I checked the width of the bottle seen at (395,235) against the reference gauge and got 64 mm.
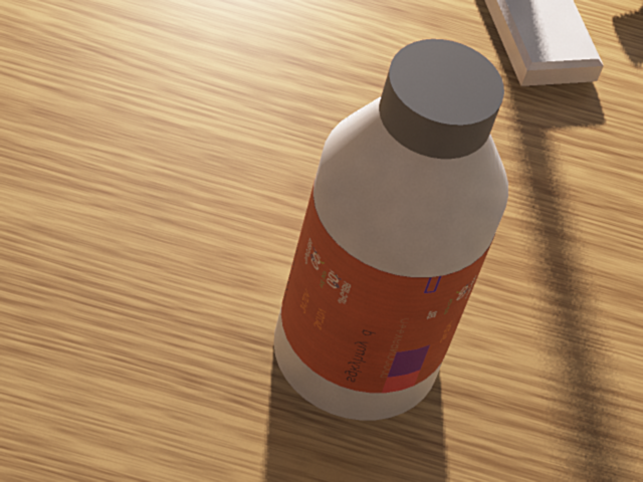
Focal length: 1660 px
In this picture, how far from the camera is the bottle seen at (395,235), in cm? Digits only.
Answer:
54.6
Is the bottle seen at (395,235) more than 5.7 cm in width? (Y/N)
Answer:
Y
